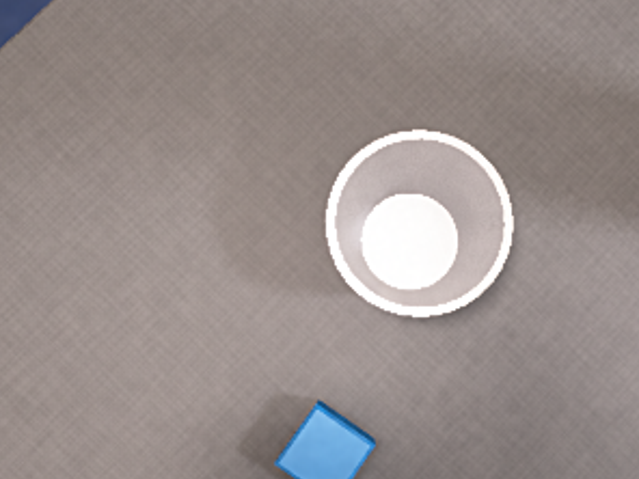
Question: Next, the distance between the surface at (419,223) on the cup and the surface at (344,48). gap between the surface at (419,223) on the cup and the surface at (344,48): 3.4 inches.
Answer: 3.4 inches.

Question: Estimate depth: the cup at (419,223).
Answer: About 17.4 inches.

